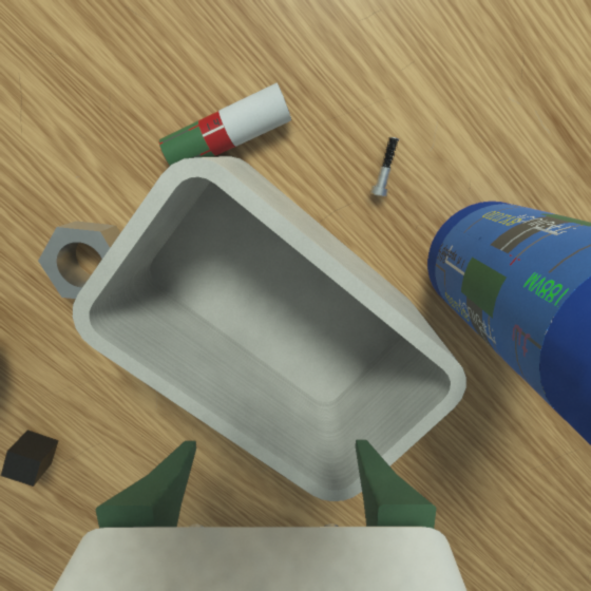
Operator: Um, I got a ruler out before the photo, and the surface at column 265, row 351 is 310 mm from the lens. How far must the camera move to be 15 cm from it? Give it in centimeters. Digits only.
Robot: 16
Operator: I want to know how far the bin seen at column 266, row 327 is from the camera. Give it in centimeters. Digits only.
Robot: 30.4
